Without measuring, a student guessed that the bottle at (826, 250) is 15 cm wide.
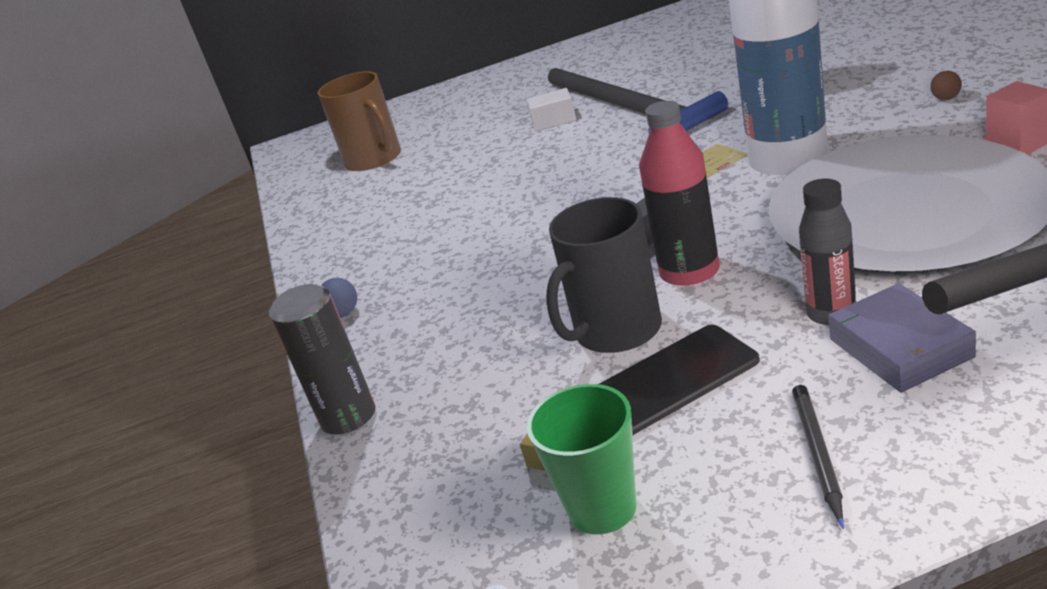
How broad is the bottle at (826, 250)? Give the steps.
Distance from the camera ~ 80.5 cm
Endpoints: (801, 253), (852, 249)
Size in the image = sqrt((852 - 801)**2 + (253 - 249)**2) = 51 px
Focal length ~ 970 px
Physical size = distance from the camera * size in the image / focal length = 80.5 * 51 / 970 = 4.2 cm
